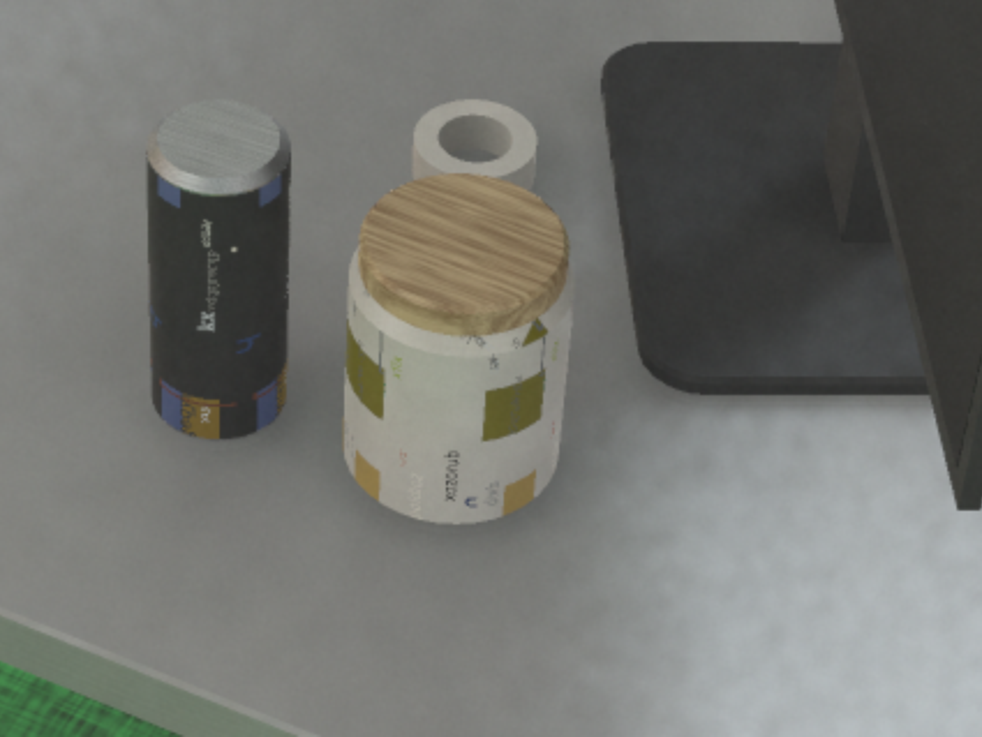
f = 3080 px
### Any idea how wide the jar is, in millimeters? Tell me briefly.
The physical width of the jar comes out to 81 mm.

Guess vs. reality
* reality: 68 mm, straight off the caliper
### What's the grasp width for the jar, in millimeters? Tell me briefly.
For the jar, the width is 68 mm.

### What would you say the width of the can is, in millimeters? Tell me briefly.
The physical width of the can comes out to 44 mm.

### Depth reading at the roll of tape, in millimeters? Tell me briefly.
The range from the camera to the roll of tape is 1123 mm.

